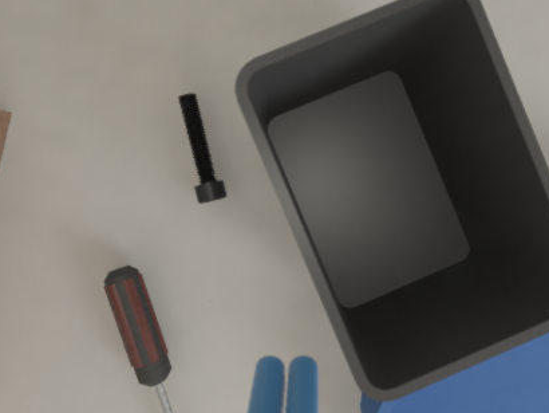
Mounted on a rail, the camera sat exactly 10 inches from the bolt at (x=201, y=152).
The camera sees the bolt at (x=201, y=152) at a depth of 10 inches.
